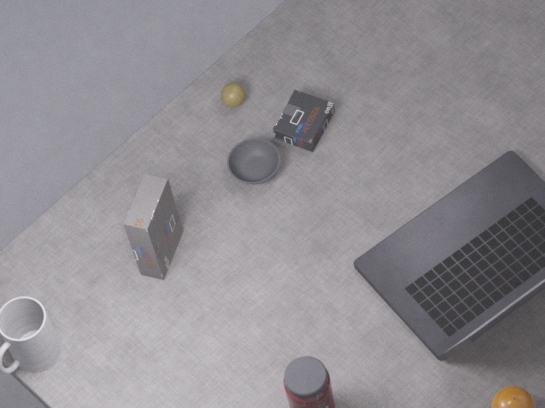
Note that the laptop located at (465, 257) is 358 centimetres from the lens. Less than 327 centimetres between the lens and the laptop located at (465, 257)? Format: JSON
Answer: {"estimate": false}
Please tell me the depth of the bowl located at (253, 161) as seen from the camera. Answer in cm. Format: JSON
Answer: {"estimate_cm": 375}
